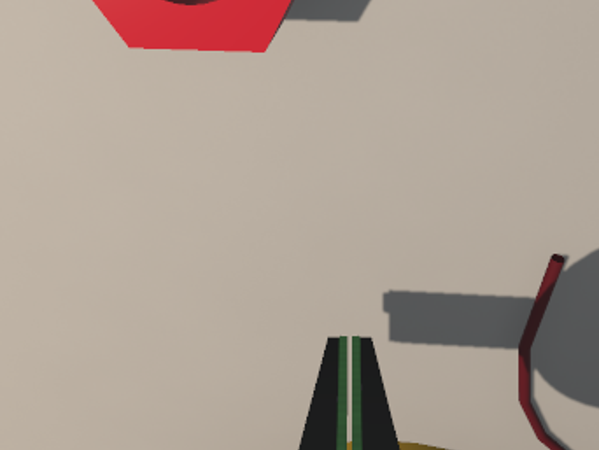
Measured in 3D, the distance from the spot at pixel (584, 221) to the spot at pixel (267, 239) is 7 centimeters.
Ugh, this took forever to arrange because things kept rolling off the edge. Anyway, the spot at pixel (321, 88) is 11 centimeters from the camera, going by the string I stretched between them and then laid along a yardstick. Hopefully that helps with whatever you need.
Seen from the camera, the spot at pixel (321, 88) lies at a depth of 11 centimeters.
